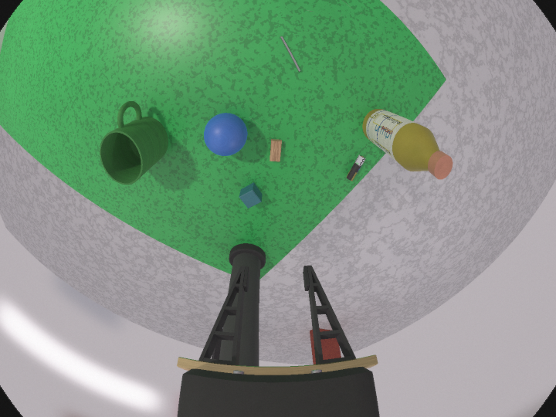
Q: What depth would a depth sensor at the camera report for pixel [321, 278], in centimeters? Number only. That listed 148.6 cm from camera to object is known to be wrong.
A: 189.5
